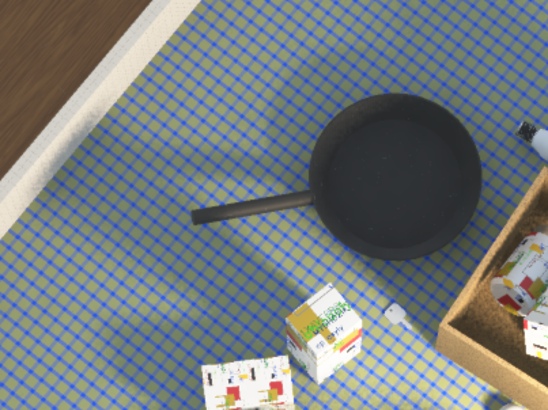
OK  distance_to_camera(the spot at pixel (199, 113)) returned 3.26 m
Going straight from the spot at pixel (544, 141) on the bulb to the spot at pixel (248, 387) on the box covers 0.41 m.
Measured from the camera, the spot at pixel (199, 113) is 3.26 m away.
